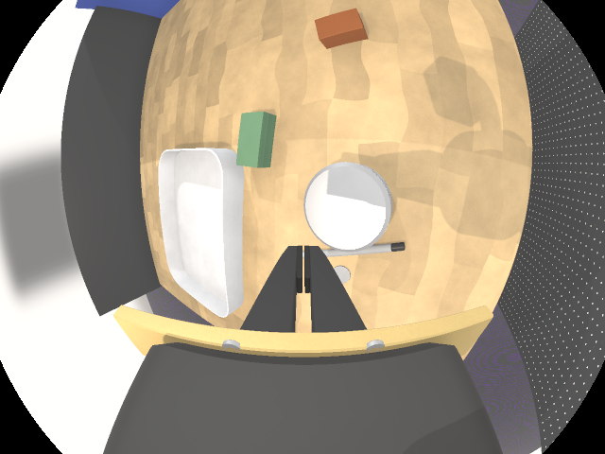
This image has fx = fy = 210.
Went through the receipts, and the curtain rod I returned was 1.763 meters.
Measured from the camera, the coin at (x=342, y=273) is 0.236 meters away.
